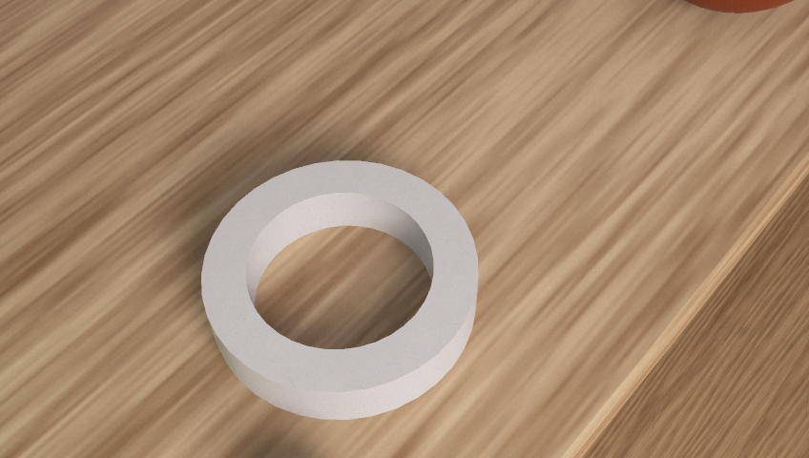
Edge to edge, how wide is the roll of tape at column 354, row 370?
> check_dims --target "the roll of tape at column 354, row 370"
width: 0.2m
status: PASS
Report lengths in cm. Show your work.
Real size = 20.0 cm, as given
There's nothing to calculate: the width is 20.0 cm.
